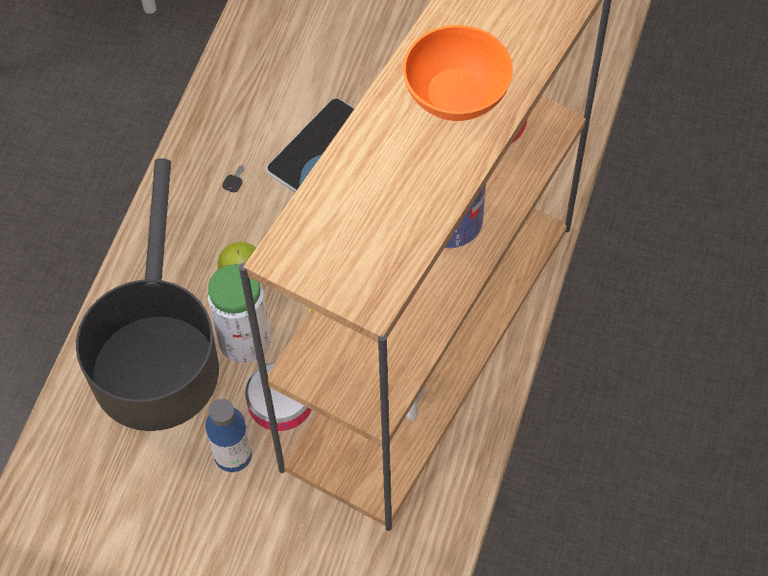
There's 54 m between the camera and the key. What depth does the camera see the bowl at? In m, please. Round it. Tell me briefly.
Its depth is about 1.6 m.
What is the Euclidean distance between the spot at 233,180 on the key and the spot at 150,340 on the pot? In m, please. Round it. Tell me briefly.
Somewhere around 0.3 m.
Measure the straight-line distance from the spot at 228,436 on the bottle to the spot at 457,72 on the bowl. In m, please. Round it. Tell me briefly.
approx 0.5 m
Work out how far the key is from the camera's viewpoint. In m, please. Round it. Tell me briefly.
54 m can't be right. It looks like about 2.1 m.
